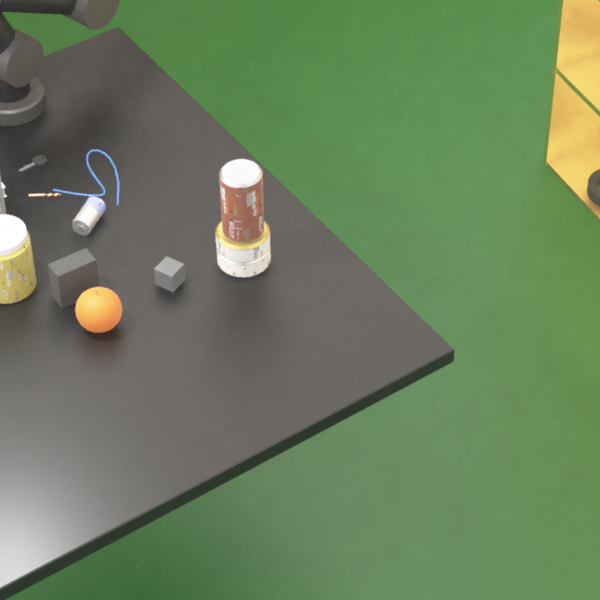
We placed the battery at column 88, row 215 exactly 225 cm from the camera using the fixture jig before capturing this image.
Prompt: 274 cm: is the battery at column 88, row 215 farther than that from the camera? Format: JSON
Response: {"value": false}

